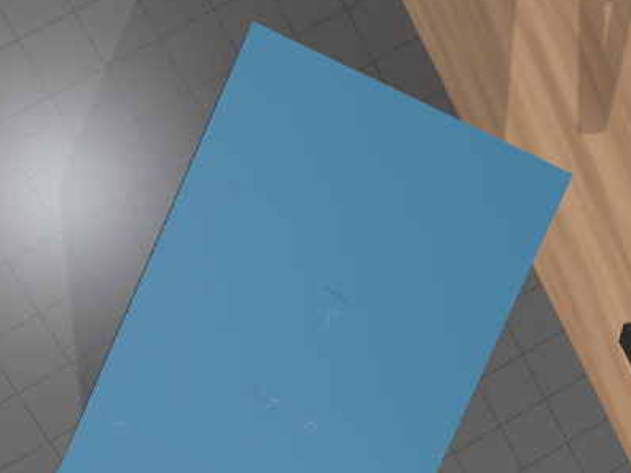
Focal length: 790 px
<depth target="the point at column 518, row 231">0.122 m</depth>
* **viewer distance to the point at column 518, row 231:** 0.122 m.
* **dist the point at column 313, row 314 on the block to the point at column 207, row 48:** 0.053 m.
